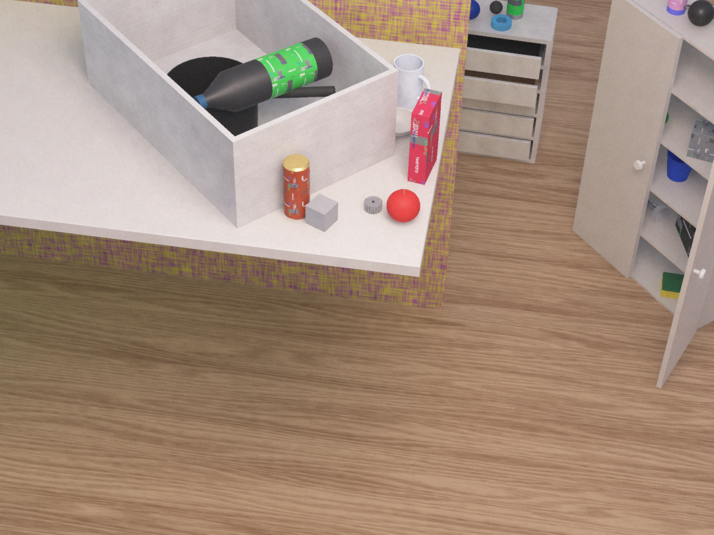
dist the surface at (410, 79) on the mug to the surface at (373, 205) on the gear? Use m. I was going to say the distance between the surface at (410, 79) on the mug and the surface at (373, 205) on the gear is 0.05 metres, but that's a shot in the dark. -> About 0.36 metres
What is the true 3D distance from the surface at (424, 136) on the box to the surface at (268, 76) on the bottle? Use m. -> About 0.34 metres
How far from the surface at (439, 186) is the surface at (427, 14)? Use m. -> About 0.53 metres
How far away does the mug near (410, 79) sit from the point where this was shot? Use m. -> About 3.02 metres
